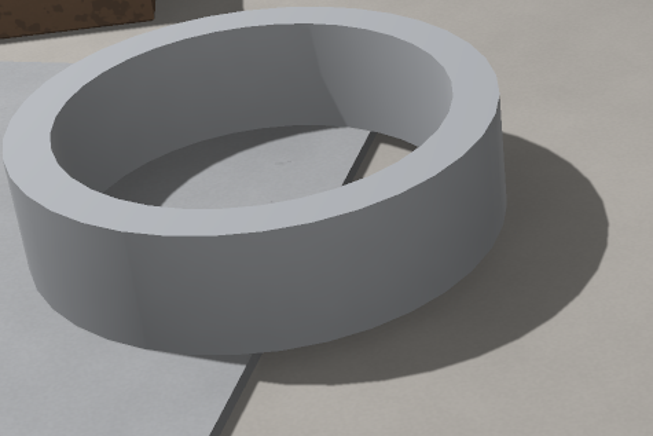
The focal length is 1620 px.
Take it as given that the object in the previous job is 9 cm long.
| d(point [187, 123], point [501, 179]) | 8 cm. |
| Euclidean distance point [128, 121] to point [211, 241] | 8 cm. |
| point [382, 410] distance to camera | 27 cm. |
